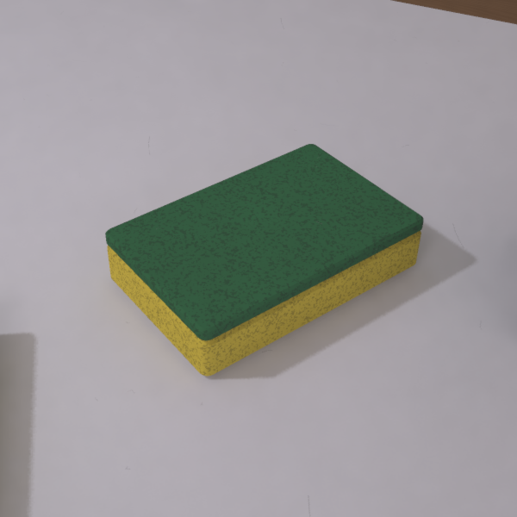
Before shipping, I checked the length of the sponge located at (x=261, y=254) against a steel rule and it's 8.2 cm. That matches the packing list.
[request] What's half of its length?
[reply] 4.1 cm.
